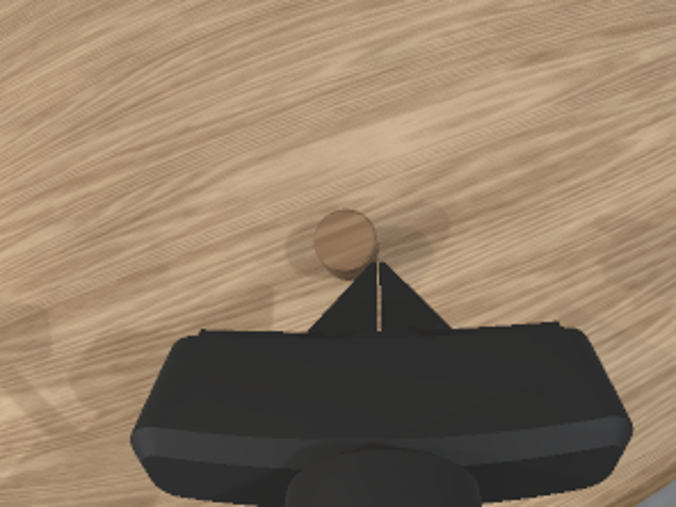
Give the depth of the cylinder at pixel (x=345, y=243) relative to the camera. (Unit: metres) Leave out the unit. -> 0.236
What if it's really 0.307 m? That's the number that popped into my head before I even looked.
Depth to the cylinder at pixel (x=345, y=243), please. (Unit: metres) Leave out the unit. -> 0.236
